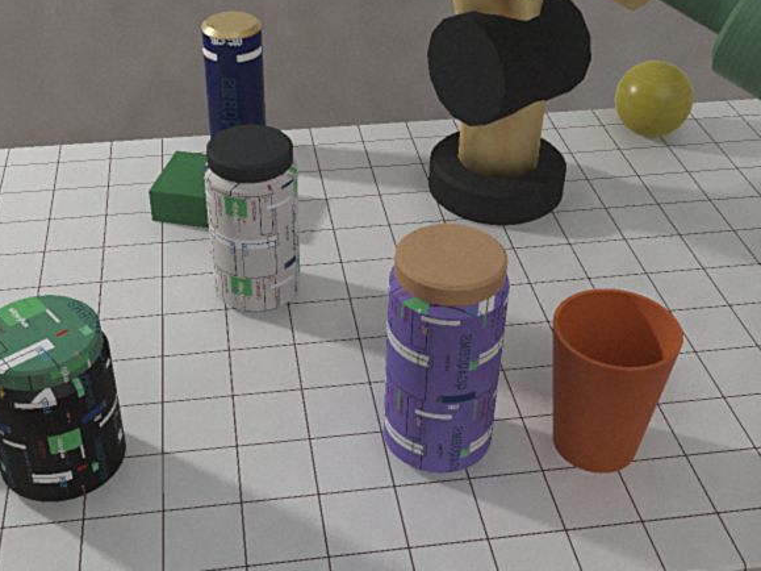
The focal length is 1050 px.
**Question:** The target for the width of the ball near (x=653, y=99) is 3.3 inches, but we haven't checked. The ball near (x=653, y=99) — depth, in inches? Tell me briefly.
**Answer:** I'd estimate 38.6 inches.

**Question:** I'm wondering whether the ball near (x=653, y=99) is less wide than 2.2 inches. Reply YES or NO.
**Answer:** NO

